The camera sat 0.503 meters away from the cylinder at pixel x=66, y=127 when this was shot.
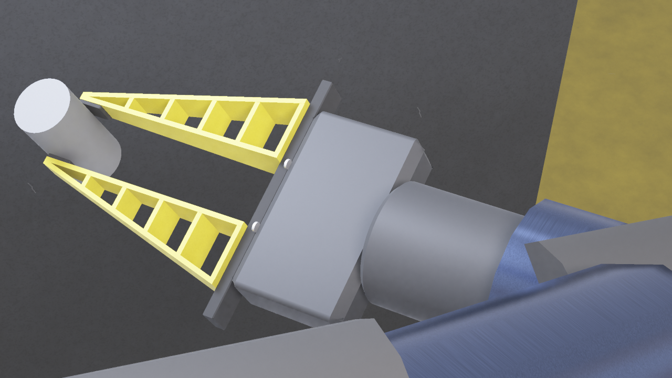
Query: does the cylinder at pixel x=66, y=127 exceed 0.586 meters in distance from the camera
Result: No
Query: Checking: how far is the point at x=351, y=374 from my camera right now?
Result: 0.25 meters
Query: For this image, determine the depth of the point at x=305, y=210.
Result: 0.466 meters
